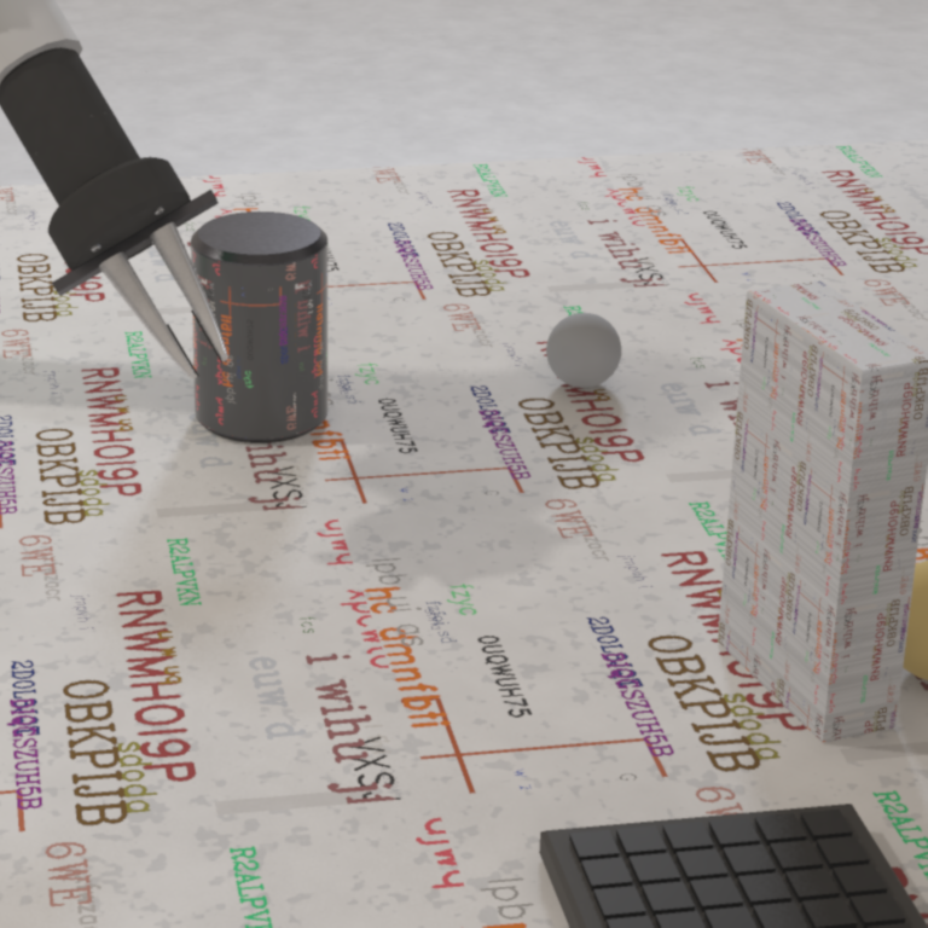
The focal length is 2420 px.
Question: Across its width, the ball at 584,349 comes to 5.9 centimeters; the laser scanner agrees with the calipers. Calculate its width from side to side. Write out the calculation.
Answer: Actual size = 5.9 cm, as given
No estimate is needed, so the answer is 5.9 cm.
